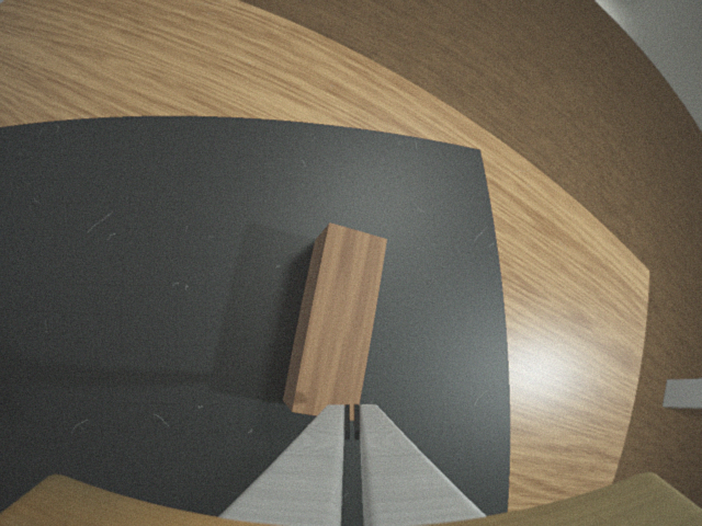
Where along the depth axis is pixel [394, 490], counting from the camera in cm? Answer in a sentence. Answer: The camera is separated from pixel [394, 490] by 7.8 centimetres.
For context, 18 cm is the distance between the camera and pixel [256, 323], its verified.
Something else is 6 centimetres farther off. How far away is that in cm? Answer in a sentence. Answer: That would be 24 centimetres.
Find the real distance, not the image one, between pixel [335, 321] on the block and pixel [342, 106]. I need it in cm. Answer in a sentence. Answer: Taking depth into account, pixel [335, 321] on the block and pixel [342, 106] are 14.5 centimetres apart.
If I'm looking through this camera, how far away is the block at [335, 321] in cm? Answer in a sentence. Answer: The block at [335, 321] is at a depth of 16.2 centimetres.
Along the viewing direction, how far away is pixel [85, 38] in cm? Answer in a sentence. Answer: The range from the camera to pixel [85, 38] is 17.6 centimetres.
